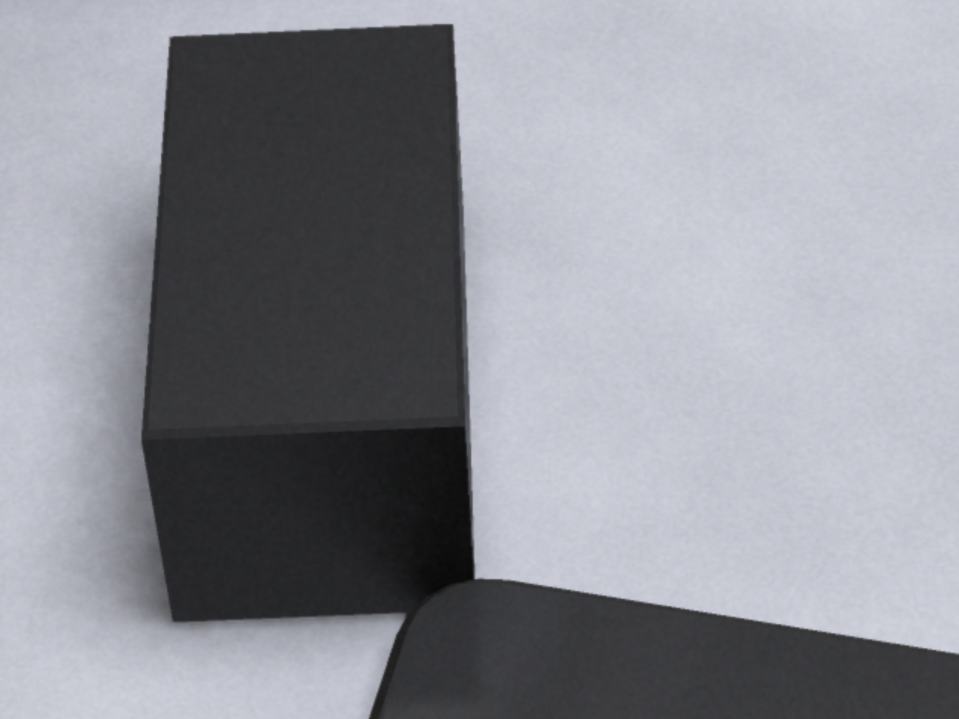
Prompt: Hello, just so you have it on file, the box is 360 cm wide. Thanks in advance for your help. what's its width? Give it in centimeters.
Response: 360 cm can't be right. It looks like about 3.7 cm.

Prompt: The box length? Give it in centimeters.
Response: about 7.7 cm

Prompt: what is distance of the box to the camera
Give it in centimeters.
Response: about 35.1 cm

